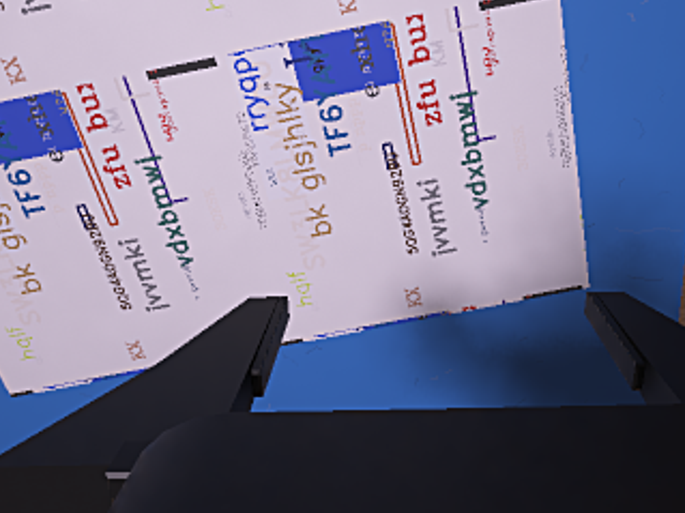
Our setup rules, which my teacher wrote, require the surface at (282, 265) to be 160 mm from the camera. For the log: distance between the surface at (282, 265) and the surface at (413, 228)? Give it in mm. 65 mm
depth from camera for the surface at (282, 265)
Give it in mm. 254 mm
